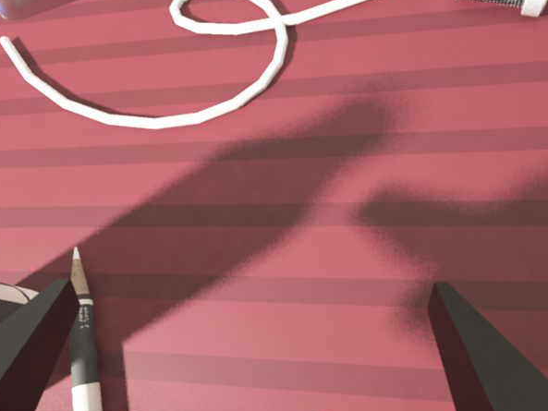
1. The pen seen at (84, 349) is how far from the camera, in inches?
7.5 in.
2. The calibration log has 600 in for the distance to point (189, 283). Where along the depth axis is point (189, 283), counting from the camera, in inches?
It looks closer to 7.9 in, so I'd double-check that 600 in.
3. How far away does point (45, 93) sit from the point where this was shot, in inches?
10.1 in.
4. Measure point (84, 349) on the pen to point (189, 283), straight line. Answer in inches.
2 in.
